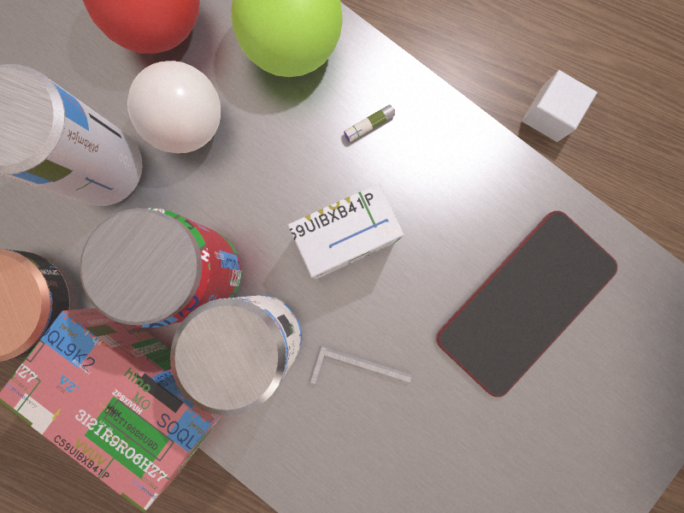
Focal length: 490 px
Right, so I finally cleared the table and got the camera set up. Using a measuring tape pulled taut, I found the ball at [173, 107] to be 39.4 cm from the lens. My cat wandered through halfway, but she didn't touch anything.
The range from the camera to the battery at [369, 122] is 45.6 cm.
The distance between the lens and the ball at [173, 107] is 39.4 cm.
